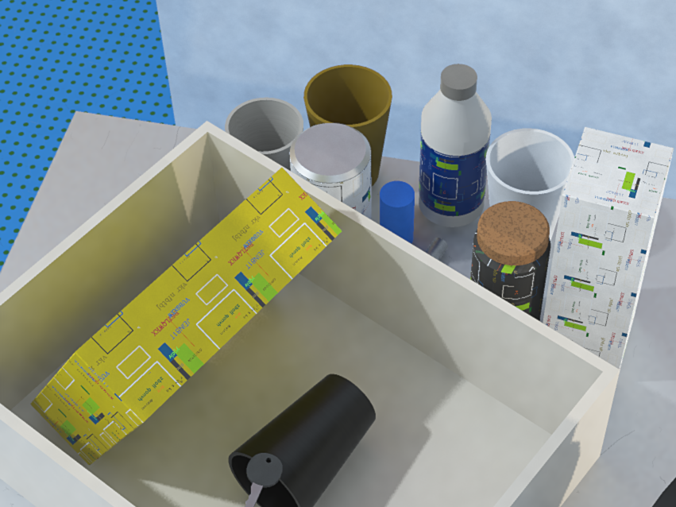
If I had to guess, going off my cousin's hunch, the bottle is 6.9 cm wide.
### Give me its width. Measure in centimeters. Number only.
5.8

